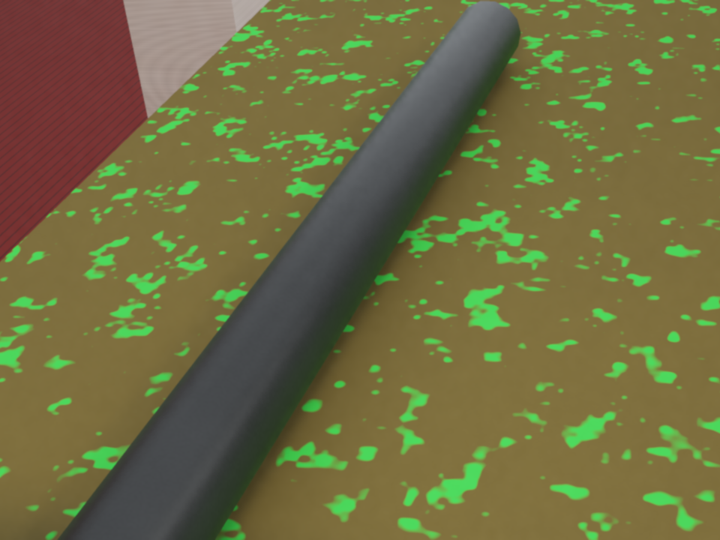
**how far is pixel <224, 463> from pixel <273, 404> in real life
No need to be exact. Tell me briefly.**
~2 centimetres

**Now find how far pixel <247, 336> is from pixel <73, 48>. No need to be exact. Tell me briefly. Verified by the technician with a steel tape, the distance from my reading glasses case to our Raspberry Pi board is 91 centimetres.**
About 308 centimetres apart.

